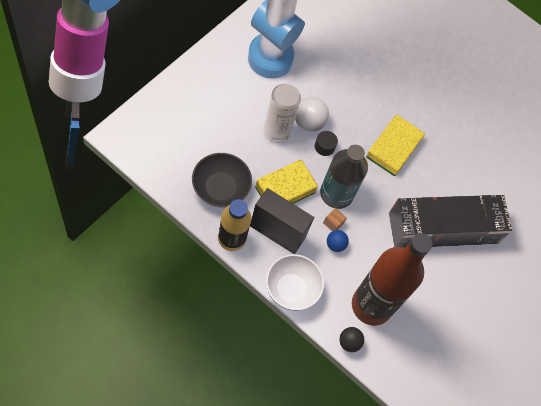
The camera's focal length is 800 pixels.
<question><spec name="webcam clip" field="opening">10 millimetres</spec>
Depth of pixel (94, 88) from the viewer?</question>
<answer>1047 millimetres</answer>
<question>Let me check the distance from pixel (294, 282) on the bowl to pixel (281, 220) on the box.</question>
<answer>126 millimetres</answer>
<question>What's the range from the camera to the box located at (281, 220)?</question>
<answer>1357 millimetres</answer>
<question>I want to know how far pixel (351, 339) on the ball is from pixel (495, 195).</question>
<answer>386 millimetres</answer>
